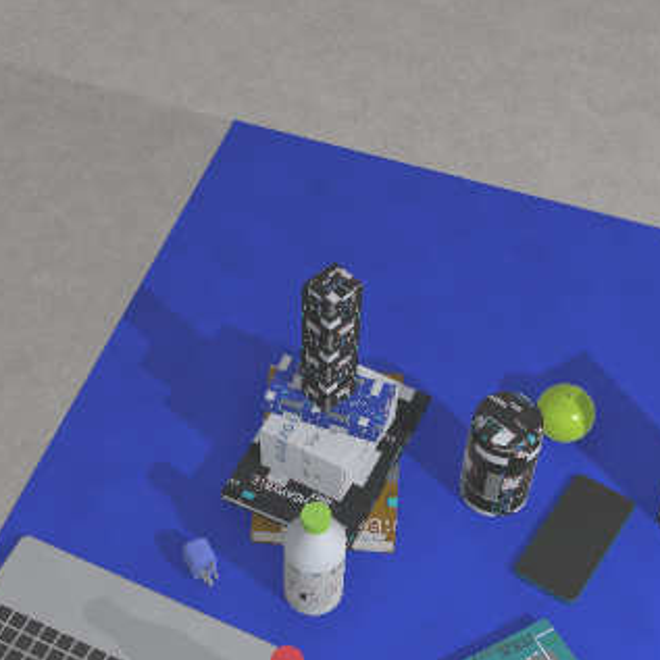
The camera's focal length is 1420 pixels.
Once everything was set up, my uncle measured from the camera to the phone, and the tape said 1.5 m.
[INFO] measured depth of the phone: 1.5 m
